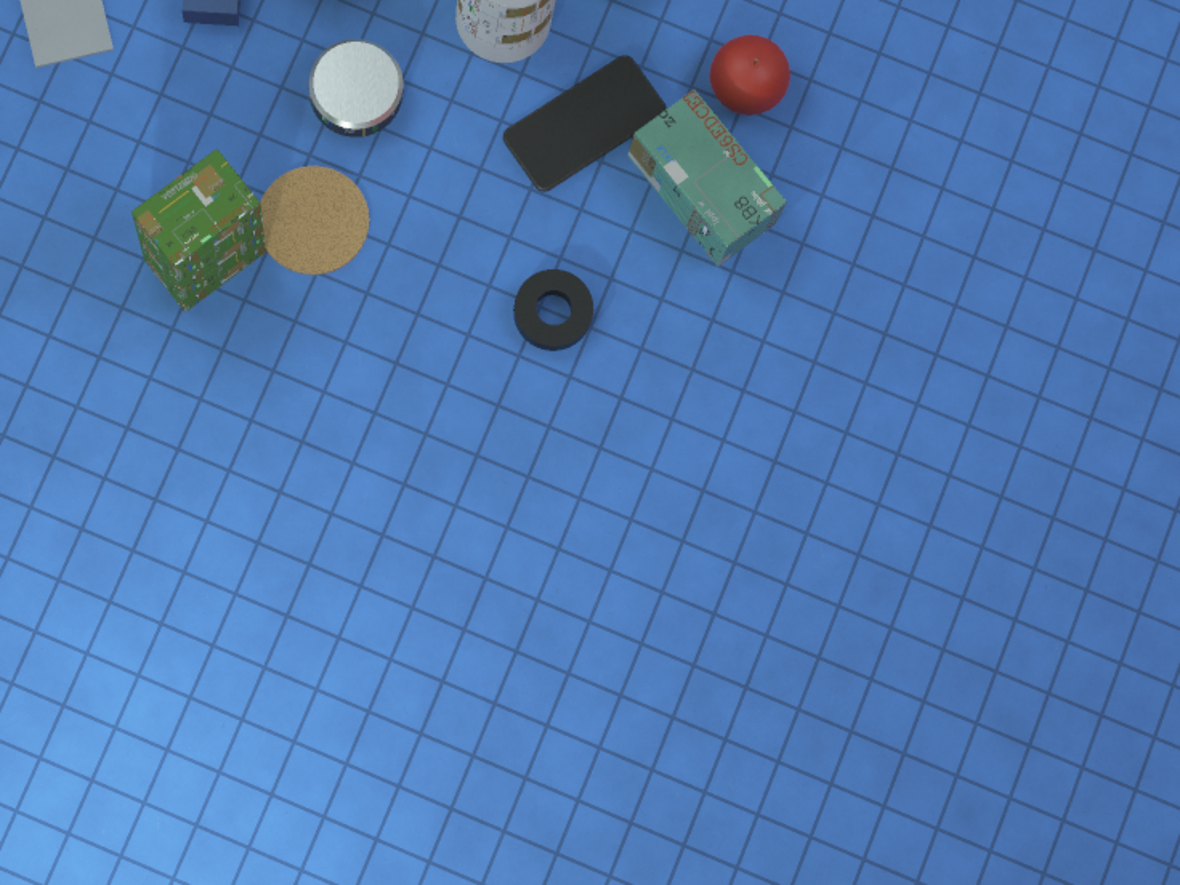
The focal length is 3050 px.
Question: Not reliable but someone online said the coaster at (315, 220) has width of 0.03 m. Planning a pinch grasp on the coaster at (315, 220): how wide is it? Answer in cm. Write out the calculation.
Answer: Depth ≈ 274.7 cm
Endpoints: (263, 226), (368, 214)
Size in pixels = √((368 - 263)² + (226 - 214)²) = 106 px
Actual size = depth · size in pixels / focal length = 274.7 · 106 / 3050 = 9.5 cm
